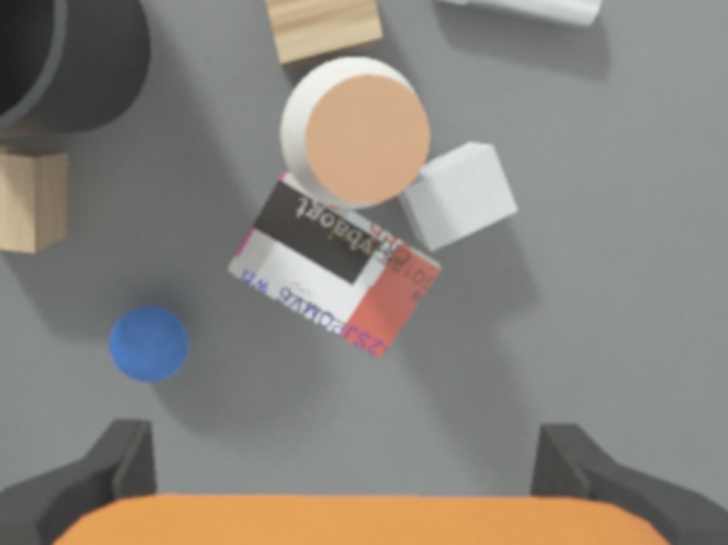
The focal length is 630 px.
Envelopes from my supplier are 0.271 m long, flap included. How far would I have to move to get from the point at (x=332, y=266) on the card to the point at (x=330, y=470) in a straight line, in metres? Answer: Around 0.11 m
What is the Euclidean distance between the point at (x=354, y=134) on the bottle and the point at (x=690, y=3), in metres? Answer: Around 0.205 m
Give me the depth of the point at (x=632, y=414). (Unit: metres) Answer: Around 0.33 m
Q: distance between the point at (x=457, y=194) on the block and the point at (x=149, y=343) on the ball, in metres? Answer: Around 0.142 m
